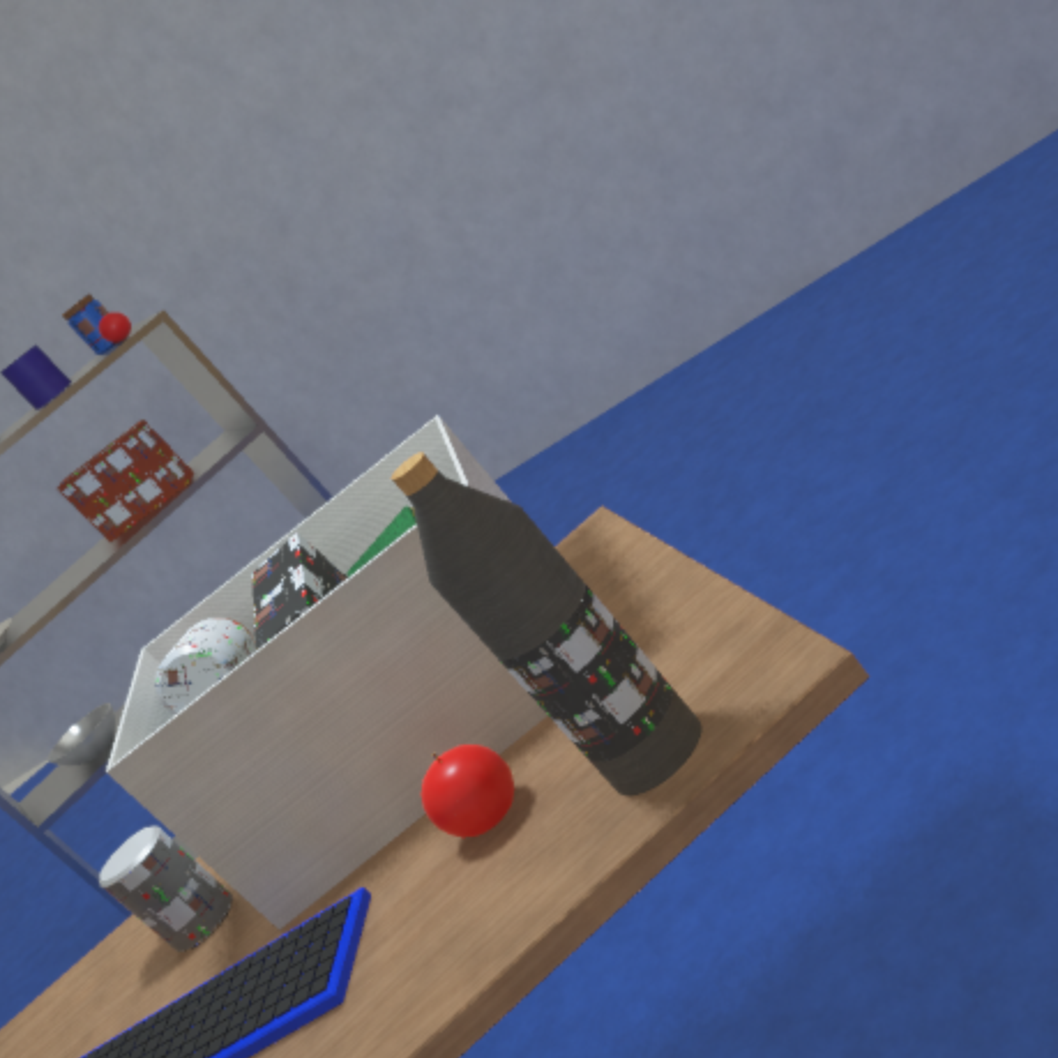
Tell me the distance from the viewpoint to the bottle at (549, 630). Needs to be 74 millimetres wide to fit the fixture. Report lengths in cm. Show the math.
True size ~ 8.4 cm
Edges: (496, 654), (582, 581)
Apparent size = sqrt((582 - 496)**2 + (654 - 581)**2) = 113 px
Focal length ~ 1430 px
Depth = focal length * true size / apparent size = 1430 * 8.4 / 113 = 106.3 cm
